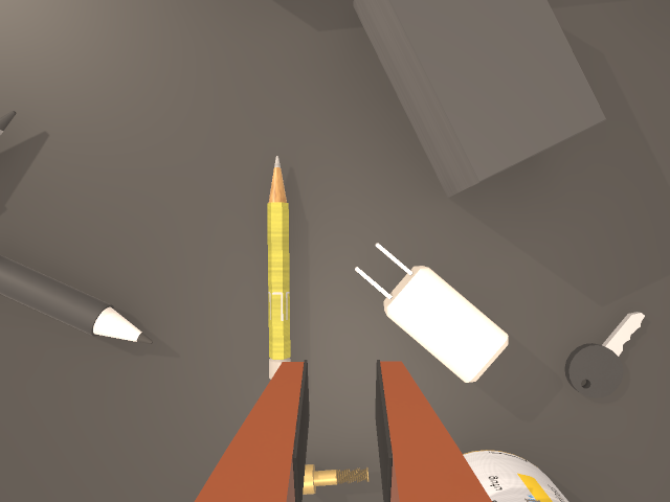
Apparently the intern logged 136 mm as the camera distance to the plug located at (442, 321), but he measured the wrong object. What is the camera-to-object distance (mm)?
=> 174 mm.
